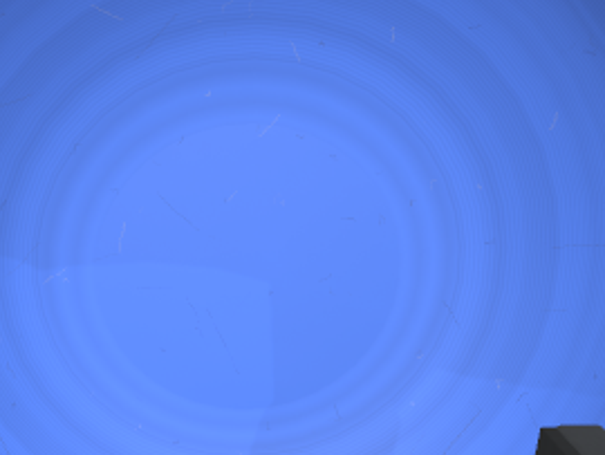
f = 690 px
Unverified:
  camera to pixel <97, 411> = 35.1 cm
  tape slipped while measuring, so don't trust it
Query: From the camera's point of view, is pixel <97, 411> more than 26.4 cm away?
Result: no
